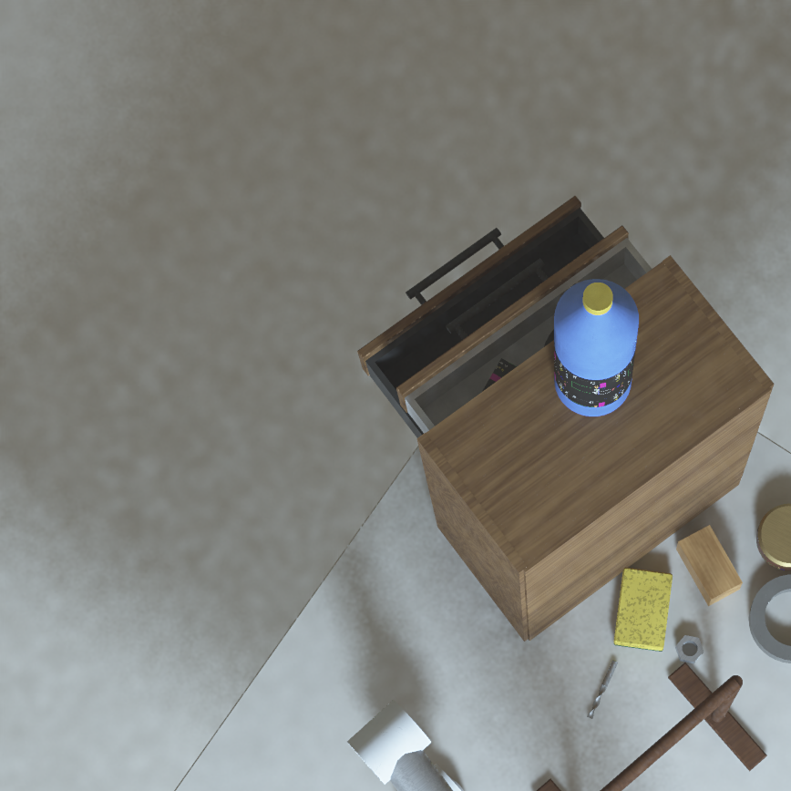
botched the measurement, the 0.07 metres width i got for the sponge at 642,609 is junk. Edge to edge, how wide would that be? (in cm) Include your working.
Depth ~ 304.0 cm
Endpoints: (619, 606), (667, 612)
Size in pixels = sqrt((667 - 619)**2 + (612 - 606)**2) = 48 px
Focal length ~ 2330 px
Real size = depth * size in pixels / focal length = 304.0 * 48 / 2330 = 6.3 cm
